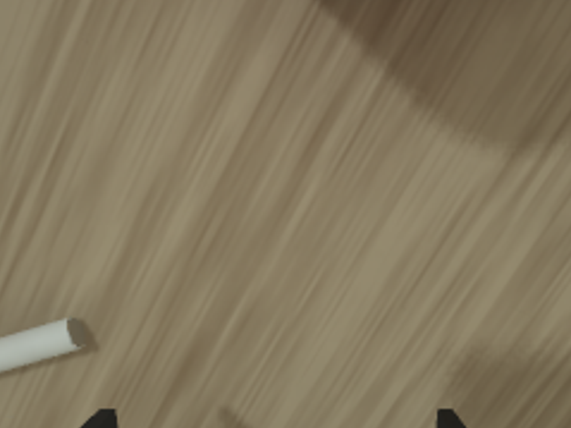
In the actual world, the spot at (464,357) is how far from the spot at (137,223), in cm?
around 11.4 cm
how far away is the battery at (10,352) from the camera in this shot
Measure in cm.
around 16.9 cm
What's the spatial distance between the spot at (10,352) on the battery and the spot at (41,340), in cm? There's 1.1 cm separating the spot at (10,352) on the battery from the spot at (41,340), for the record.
1.1 cm
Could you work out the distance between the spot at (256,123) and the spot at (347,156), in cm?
around 2.9 cm
